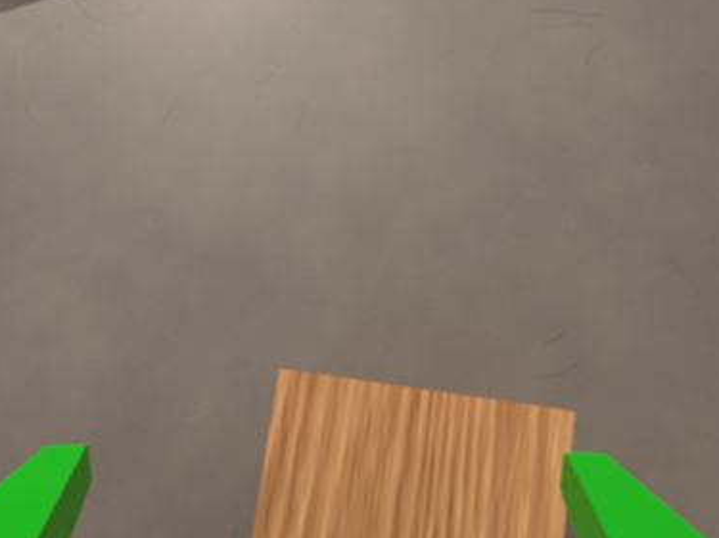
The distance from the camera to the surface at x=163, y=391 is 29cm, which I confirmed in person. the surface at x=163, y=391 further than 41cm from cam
Nope.
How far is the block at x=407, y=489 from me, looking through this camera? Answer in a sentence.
It's 19.3cm away.
